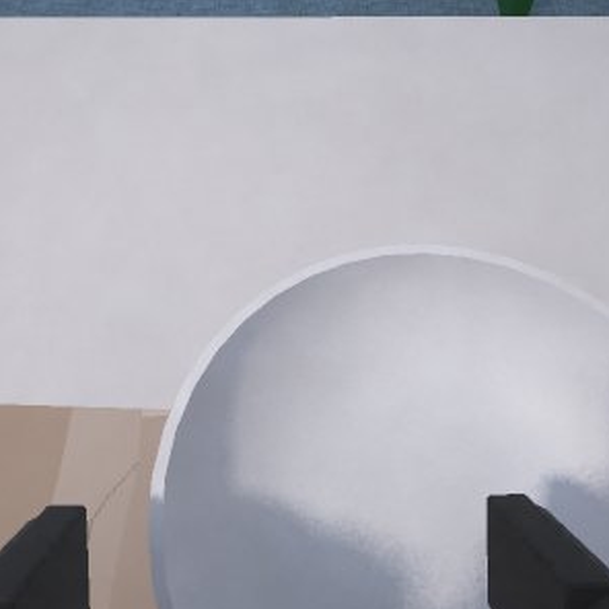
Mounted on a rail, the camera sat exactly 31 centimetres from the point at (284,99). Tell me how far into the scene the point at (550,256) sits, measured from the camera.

26.1 centimetres

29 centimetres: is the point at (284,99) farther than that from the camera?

yes

